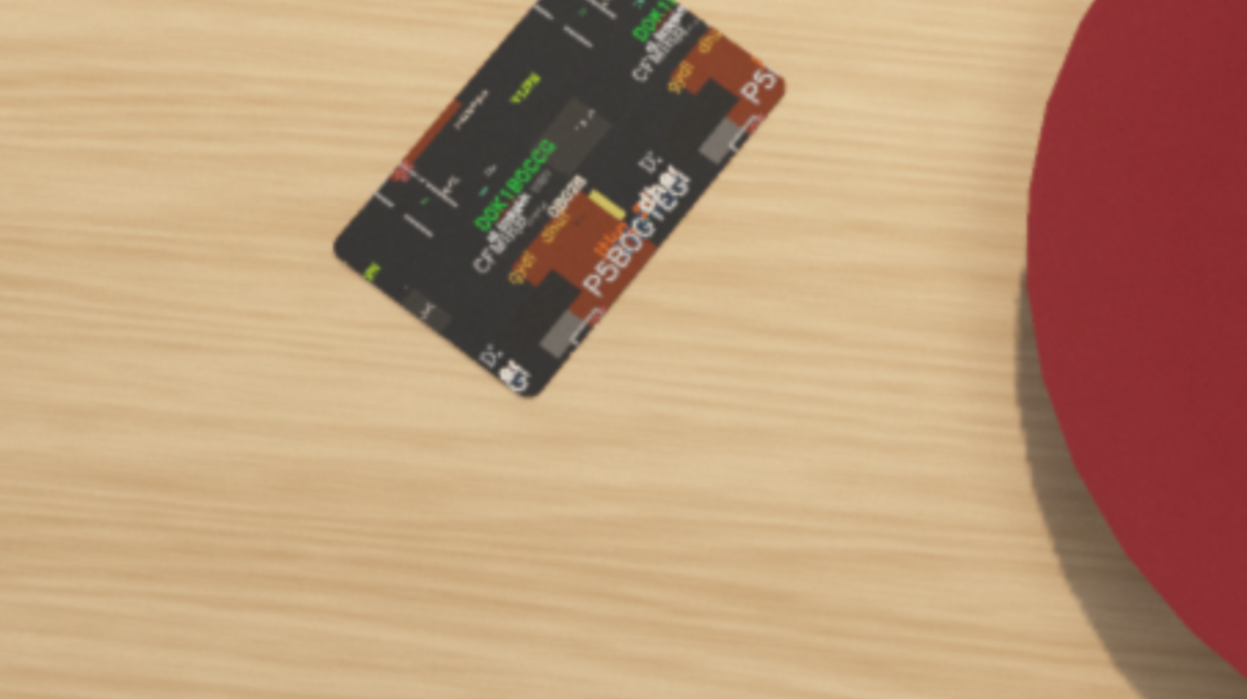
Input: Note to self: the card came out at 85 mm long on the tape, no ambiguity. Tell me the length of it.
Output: 85 mm
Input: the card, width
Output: approx. 53 mm
